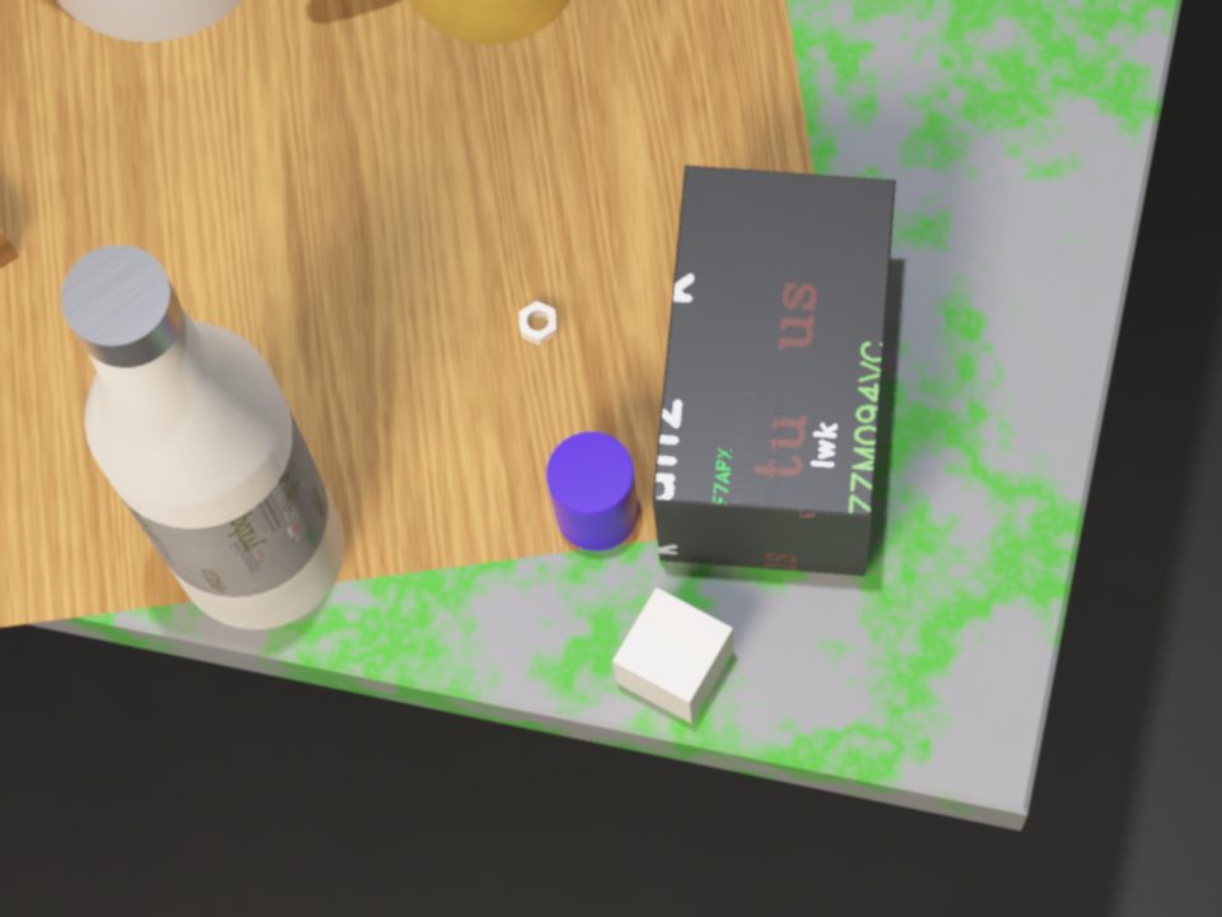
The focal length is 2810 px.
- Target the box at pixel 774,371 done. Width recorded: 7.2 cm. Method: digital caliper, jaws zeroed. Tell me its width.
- 7.2 cm.
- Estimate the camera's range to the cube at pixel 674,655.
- 95.2 cm.
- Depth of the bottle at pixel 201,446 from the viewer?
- 83.6 cm.
